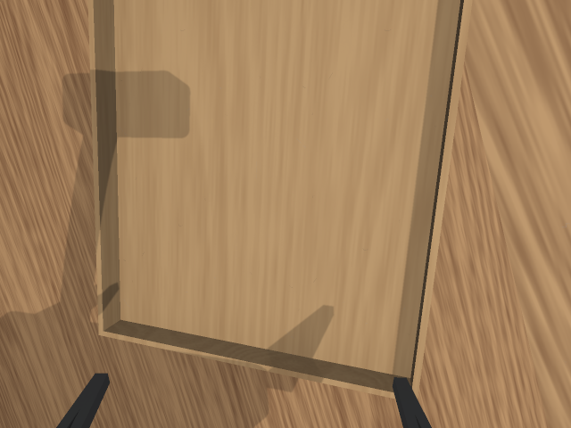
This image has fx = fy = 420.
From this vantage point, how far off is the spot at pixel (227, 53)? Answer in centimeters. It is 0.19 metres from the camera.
19 cm

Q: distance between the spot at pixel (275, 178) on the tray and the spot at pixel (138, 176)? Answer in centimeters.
7.3 cm

